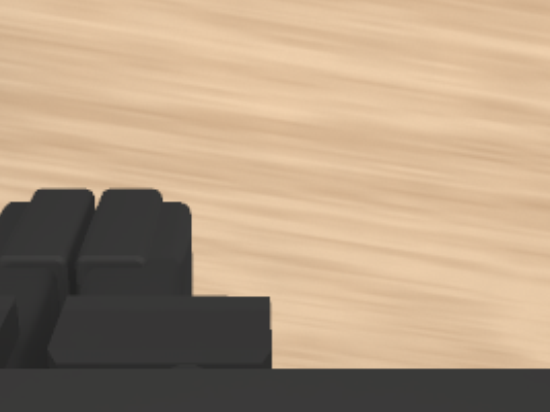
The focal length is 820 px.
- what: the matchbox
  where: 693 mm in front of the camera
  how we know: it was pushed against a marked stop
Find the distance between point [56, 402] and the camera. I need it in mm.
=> ~69 mm
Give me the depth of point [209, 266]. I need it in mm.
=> ~301 mm
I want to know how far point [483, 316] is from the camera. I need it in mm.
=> ~313 mm
